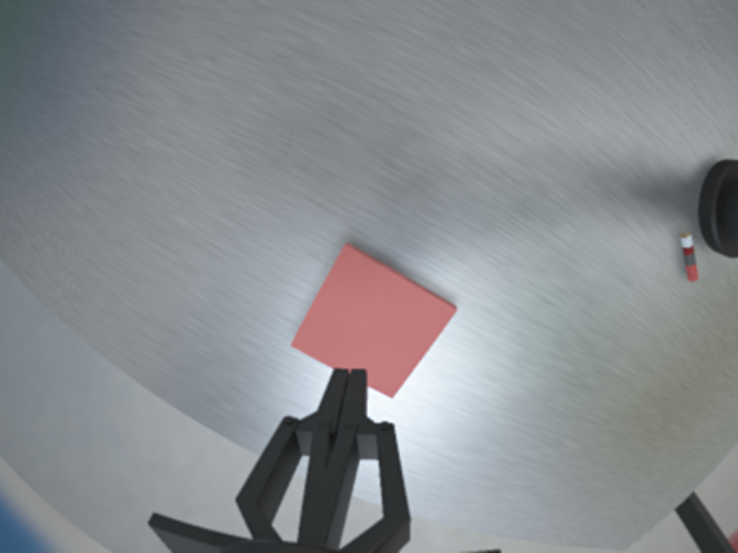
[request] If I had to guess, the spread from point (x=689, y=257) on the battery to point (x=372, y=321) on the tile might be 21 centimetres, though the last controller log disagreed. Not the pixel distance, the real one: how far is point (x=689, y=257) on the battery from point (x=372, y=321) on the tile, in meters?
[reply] 0.27
